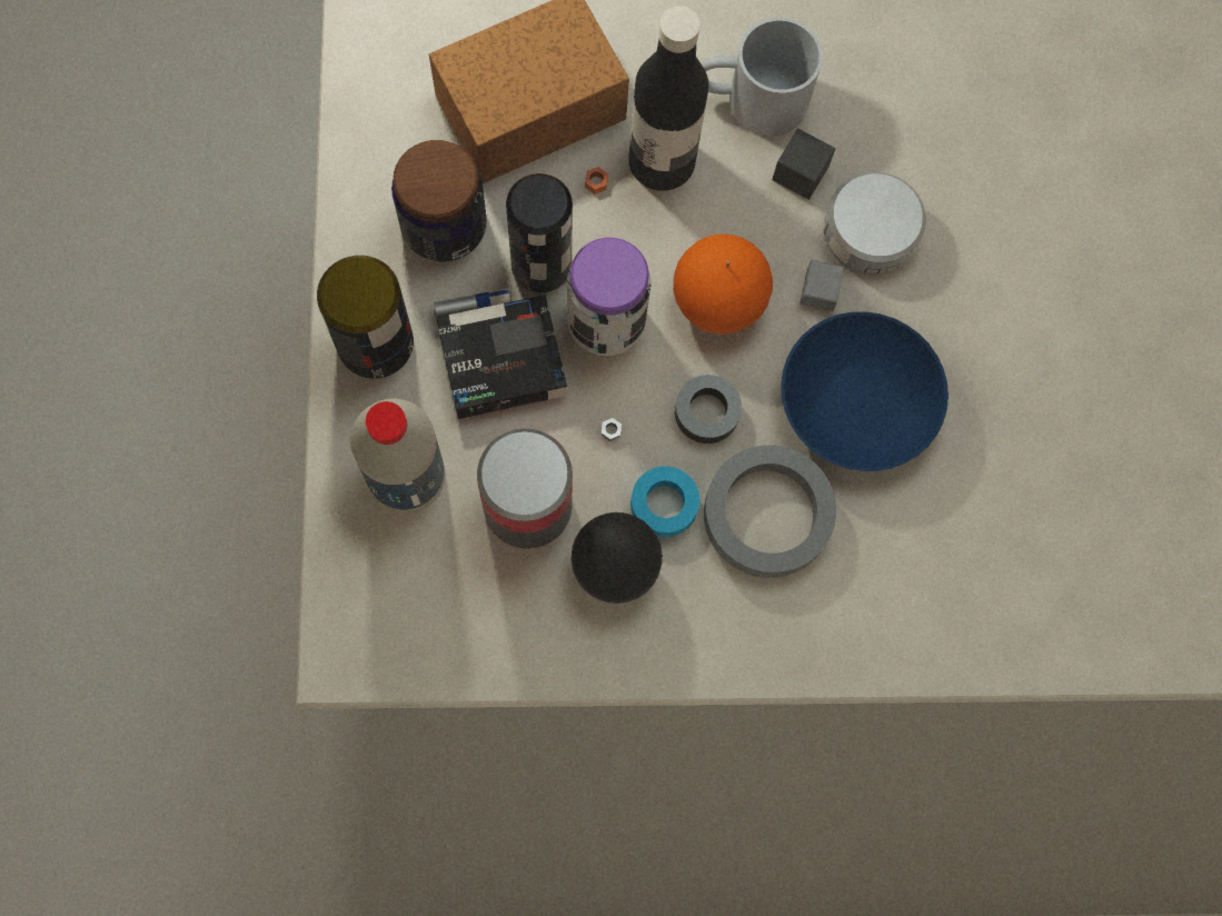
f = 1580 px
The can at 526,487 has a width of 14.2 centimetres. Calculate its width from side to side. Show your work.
Actual size ≈ 14.2 cm, as given
No estimate is needed, so the answer is 14.2 cm.
